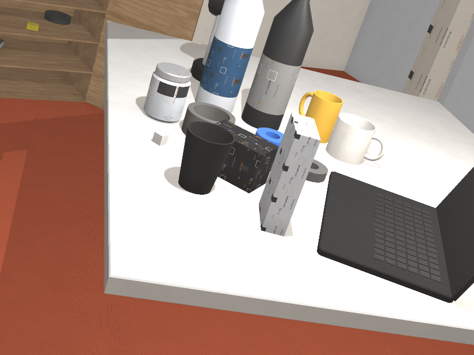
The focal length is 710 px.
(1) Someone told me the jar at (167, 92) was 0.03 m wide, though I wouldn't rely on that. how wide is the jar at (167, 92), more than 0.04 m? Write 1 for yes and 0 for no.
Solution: 1
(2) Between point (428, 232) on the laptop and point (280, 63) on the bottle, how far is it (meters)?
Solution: 0.46
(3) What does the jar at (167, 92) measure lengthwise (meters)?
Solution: 0.12
